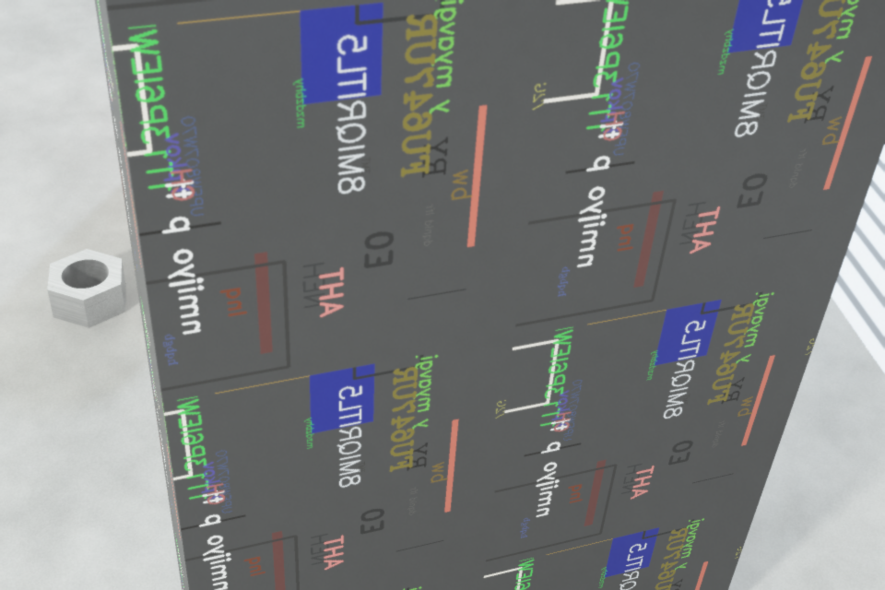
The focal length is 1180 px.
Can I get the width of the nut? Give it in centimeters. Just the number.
3.4

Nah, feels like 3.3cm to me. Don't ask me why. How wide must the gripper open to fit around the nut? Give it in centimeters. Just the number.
3.4

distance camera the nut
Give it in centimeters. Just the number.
55.2

